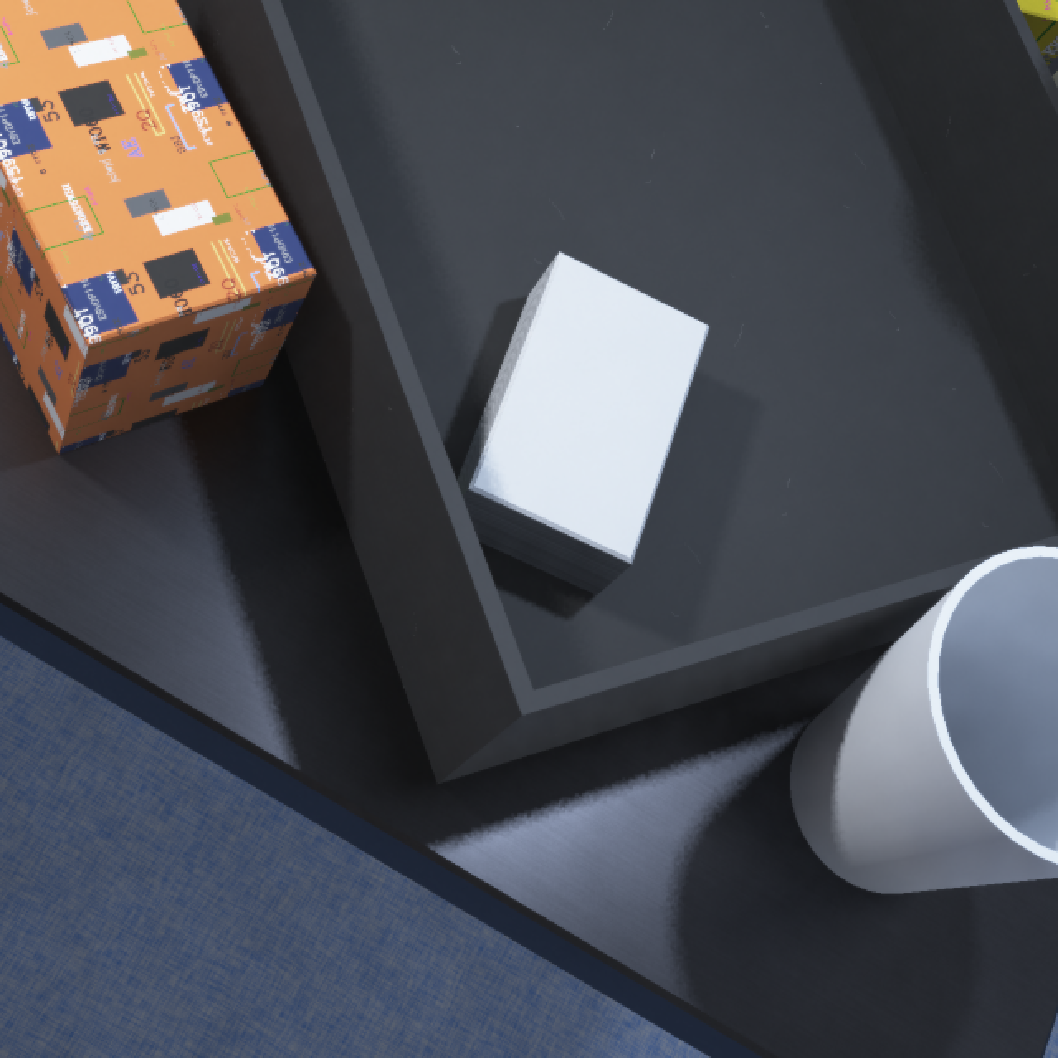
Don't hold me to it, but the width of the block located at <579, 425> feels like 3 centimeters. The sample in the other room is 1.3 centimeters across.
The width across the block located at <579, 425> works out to 6 centimeters.
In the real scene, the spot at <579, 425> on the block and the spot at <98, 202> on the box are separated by 15 centimeters, point to point.
